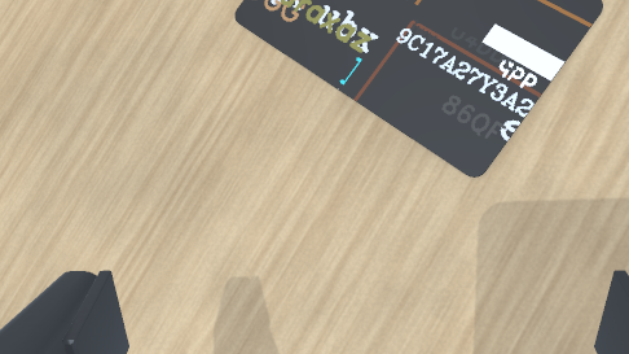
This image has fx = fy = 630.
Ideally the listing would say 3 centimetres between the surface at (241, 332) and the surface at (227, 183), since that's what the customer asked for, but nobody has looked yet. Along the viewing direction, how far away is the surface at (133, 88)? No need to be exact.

It's roughly 19 centimetres from the lens.

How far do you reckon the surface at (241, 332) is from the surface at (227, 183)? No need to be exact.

I'd say 4 centimetres.

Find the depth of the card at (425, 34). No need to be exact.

The card at (425, 34) sits about 16 centimetres away.

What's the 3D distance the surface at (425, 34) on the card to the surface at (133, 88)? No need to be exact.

Around 9 centimetres, point to point.

